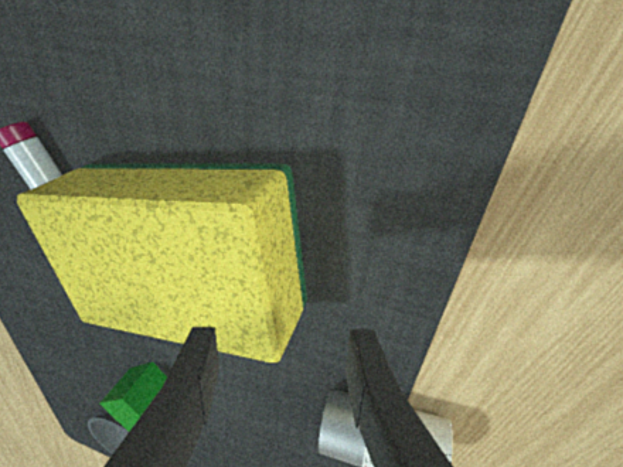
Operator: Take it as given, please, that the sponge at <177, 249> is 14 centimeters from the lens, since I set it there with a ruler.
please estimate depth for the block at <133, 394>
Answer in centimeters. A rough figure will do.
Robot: Depth: 26 centimeters.
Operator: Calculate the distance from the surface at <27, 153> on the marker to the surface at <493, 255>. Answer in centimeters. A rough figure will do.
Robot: It comes to 23 centimeters.
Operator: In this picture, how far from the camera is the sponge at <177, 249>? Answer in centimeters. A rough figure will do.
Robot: According to the information above, 14 centimeters.
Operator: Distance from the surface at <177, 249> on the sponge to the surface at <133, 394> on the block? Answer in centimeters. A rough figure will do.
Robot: Straight line: 18 centimeters.
